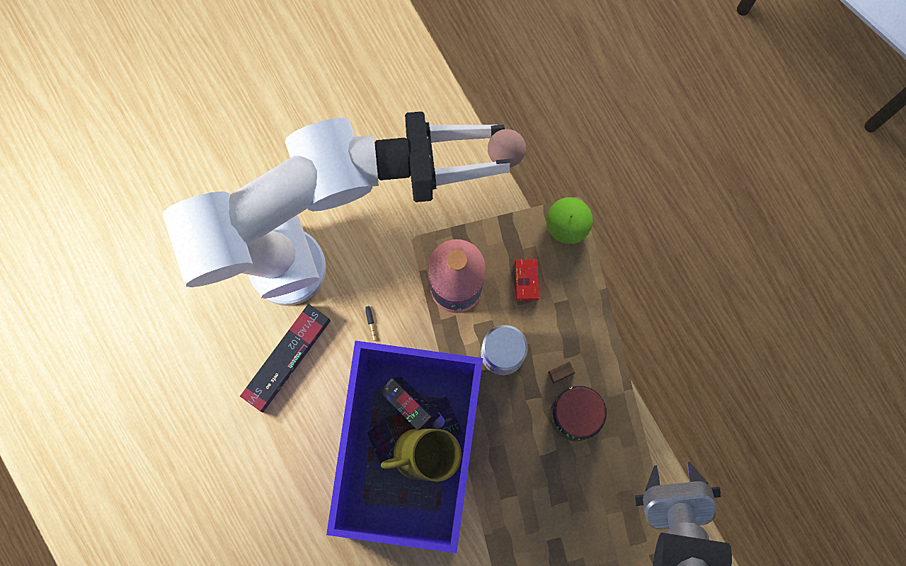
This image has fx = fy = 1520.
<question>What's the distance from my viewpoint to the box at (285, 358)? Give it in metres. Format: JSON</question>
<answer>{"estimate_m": 2.52}</answer>
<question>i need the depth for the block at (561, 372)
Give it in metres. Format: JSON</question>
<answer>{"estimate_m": 2.53}</answer>
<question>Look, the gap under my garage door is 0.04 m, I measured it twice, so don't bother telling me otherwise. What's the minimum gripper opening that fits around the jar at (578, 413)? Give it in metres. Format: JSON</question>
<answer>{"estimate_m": 0.09}</answer>
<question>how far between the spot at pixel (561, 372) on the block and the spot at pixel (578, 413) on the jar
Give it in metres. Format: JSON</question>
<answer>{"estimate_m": 0.1}</answer>
